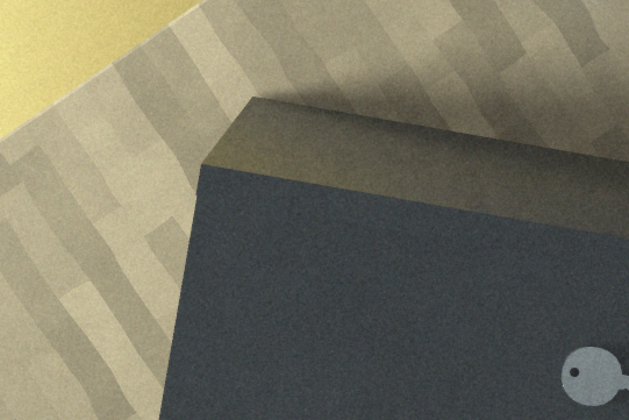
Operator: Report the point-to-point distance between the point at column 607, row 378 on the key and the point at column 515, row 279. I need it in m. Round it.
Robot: 0.06 m
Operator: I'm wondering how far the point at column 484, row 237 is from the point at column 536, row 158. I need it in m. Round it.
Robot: 0.41 m
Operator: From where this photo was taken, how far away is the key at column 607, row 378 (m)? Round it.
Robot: 1.03 m
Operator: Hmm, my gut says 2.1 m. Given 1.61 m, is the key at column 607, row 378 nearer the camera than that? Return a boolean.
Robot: true
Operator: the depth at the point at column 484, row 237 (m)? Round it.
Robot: 1.03 m
